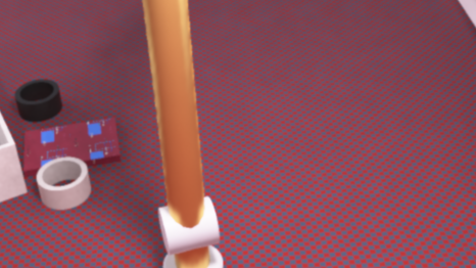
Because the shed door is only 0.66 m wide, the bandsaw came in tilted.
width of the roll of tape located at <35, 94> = 0.09 m.
